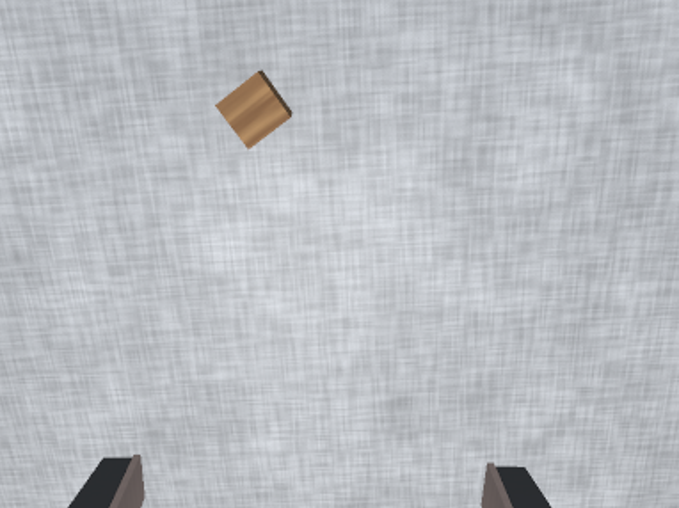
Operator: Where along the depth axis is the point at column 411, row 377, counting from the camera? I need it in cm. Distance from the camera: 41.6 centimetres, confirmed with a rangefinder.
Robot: 41.6 cm
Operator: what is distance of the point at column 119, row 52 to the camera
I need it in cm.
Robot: 34.3 cm
